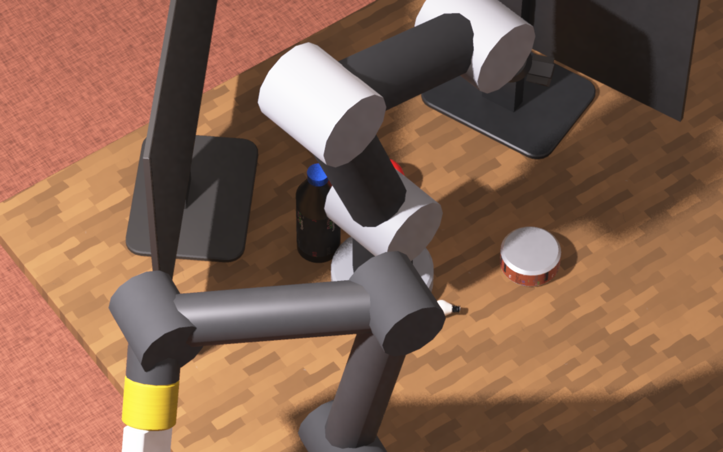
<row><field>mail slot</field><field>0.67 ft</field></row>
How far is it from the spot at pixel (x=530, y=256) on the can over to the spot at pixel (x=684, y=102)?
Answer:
1 ft
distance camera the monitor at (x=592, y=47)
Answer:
13.6 ft
